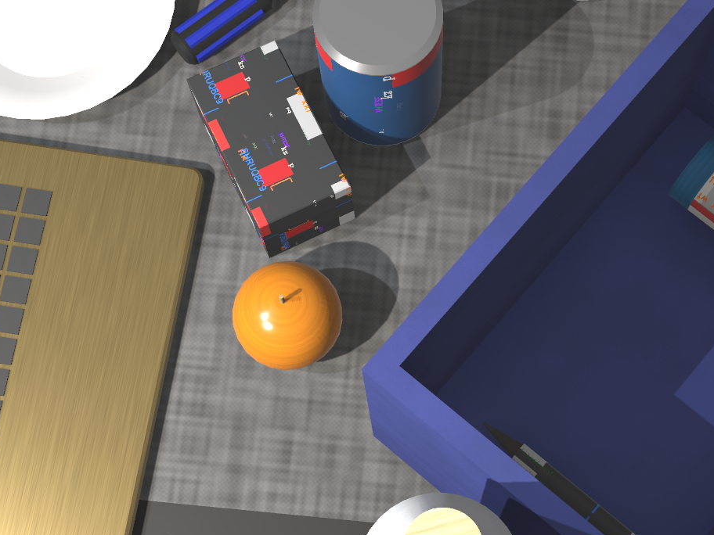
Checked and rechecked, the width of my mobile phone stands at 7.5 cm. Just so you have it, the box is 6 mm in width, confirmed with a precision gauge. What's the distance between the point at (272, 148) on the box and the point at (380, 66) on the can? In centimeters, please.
~8.7 cm.
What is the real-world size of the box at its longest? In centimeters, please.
~11.7 cm.
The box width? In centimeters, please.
6 mm can't be right. It looks like about 6 cm.
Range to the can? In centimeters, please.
~78.6 cm.
